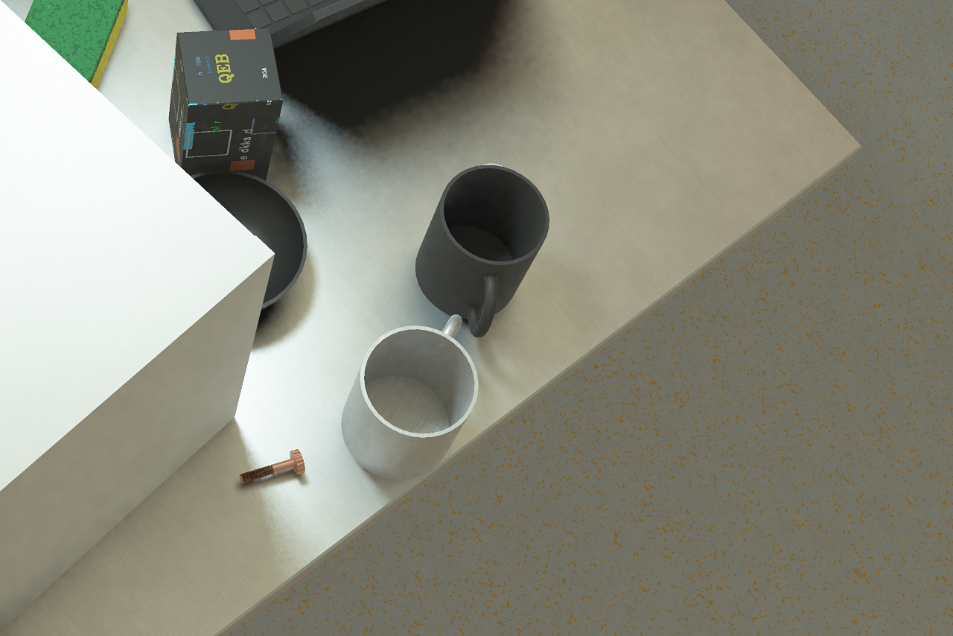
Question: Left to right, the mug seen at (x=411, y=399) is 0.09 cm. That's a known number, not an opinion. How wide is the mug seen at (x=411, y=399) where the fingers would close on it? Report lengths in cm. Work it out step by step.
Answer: 0.09 cm can't be right, so I'll go by the picture.
Depth ≈ 127.7 cm
Edge pixels: (359, 371), (468, 416)
Size in the image = √((468 - 359)² + (416 - 371)²) = 118 px
Focal length ≈ 1650 px
True size = depth · size in the image / focal length = 127.7 · 118 / 1650 = 9.1 cm
